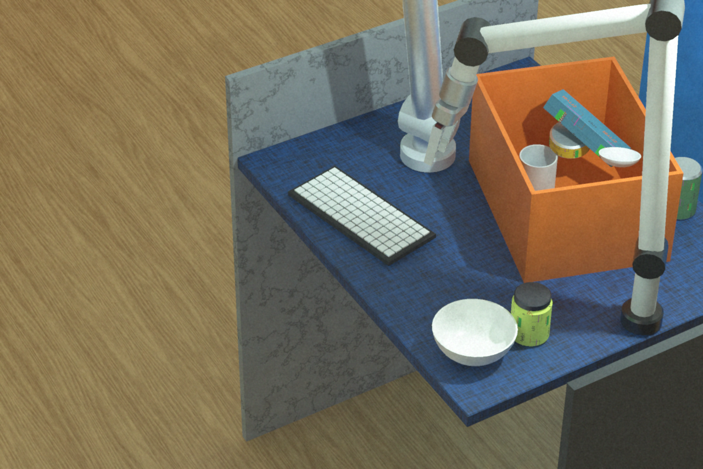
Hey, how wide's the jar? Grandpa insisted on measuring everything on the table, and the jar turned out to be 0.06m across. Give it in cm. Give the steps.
True size: about 6.0 cm (as stated)
So the width is 6.0 cm.
